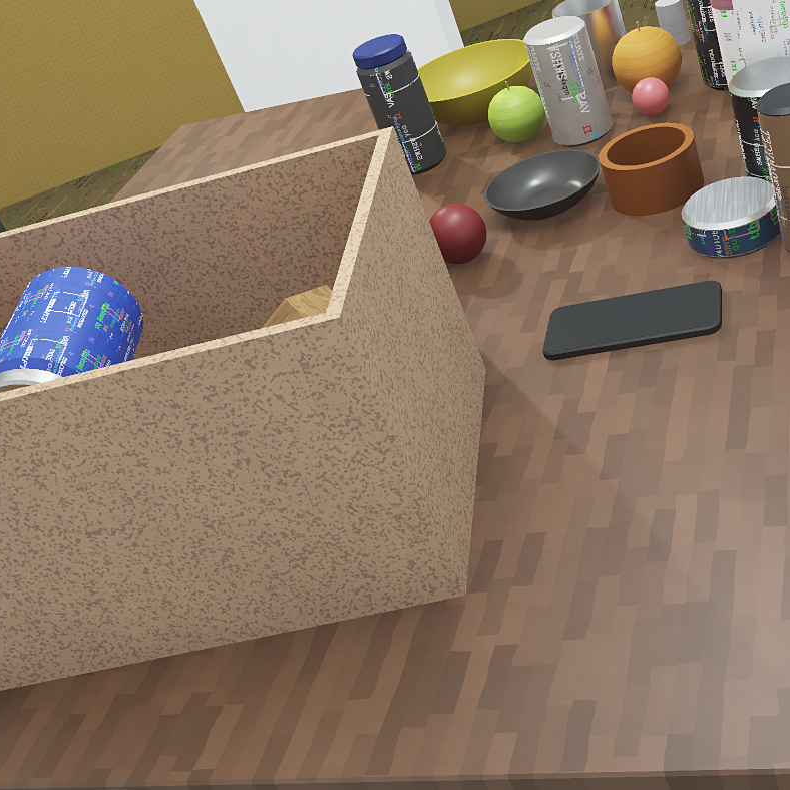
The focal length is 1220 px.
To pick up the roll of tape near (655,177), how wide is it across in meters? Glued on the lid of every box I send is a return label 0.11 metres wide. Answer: 0.09
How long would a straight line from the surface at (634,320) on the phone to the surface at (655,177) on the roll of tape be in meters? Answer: 0.19
